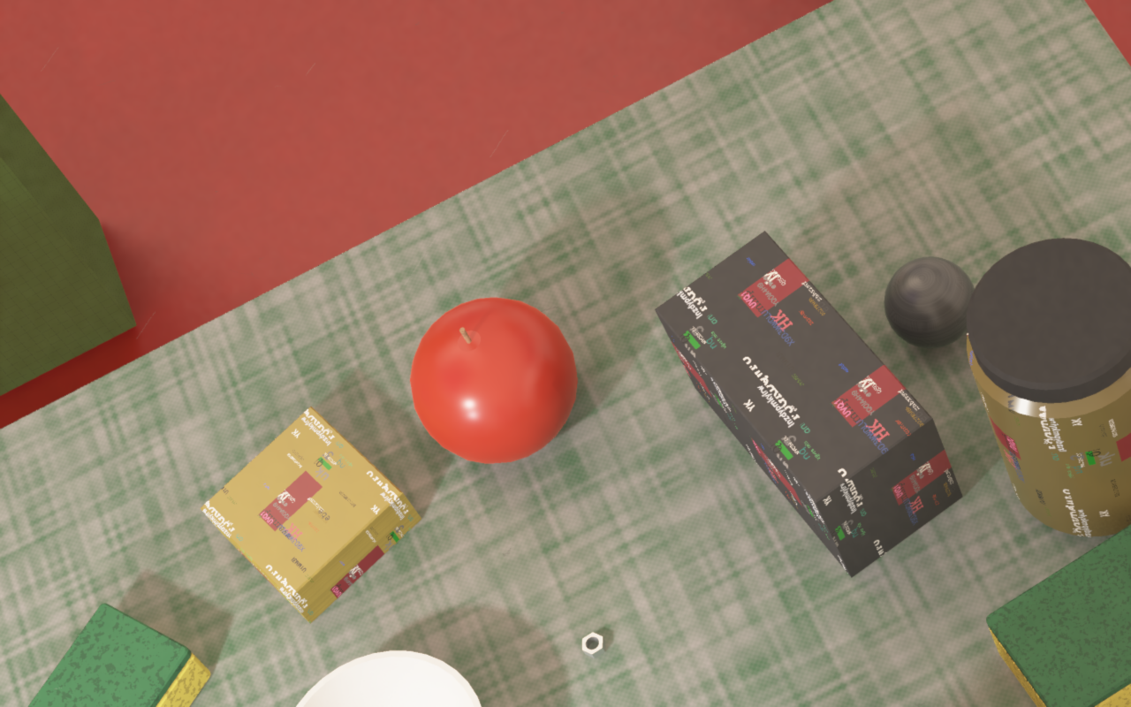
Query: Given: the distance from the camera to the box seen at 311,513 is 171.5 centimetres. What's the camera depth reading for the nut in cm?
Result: 165cm.
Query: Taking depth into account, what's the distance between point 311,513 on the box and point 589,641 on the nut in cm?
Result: I get 19.5cm.
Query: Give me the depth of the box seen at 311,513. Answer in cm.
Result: Depth: 171.5cm.
